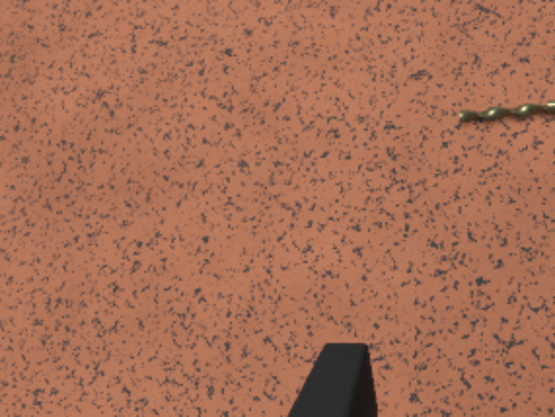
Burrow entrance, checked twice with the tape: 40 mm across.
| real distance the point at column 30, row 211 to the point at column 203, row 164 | 77 mm. |
